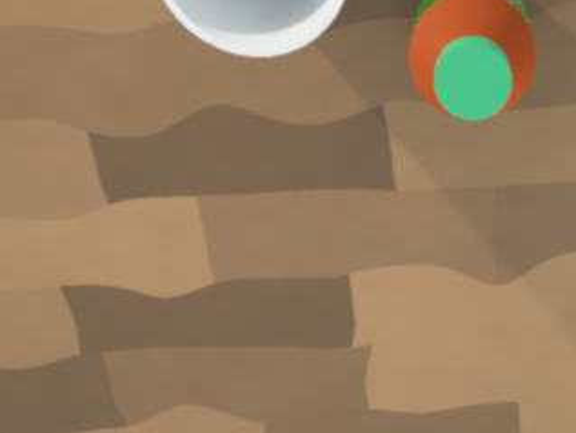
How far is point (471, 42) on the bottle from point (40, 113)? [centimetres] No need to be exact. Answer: 27 cm
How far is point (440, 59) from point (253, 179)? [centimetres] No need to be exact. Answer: 19 cm
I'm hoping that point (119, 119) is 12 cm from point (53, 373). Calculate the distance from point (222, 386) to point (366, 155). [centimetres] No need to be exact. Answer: 17 cm
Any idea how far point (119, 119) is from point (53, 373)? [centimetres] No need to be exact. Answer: 17 cm
